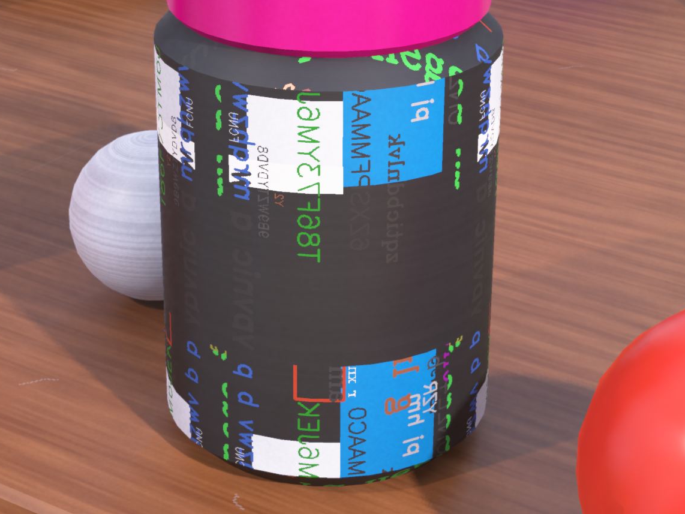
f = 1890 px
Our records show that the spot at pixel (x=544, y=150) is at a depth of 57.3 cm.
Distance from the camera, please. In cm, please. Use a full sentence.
The scene depth at the spot at pixel (x=544, y=150) is 57.3 cm.
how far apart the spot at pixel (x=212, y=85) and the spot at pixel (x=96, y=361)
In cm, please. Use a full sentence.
The segment joining the spot at pixel (x=212, y=85) and the spot at pixel (x=96, y=361) has a length of 11 cm.
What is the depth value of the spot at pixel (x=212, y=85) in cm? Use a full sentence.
Measured from the camera, the spot at pixel (x=212, y=85) is 36.5 cm away.
